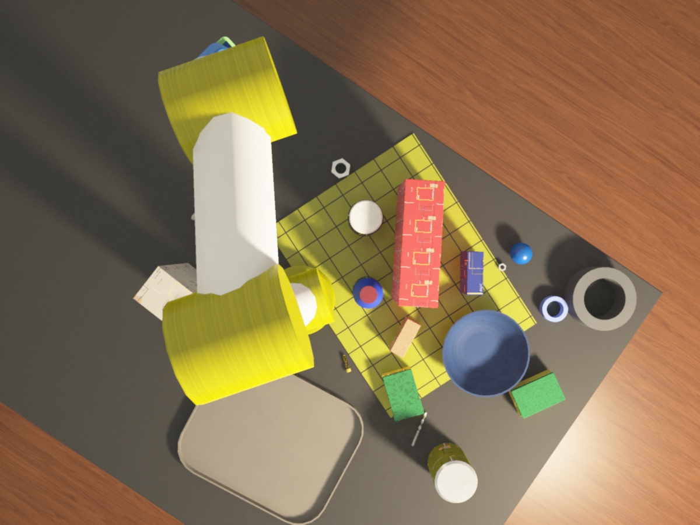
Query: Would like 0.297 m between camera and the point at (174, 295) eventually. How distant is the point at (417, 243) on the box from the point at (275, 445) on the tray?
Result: About 0.487 m.
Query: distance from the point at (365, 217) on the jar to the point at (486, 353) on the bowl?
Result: About 0.361 m.
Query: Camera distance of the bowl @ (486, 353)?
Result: About 1.221 m.
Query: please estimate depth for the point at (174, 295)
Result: About 1.033 m.
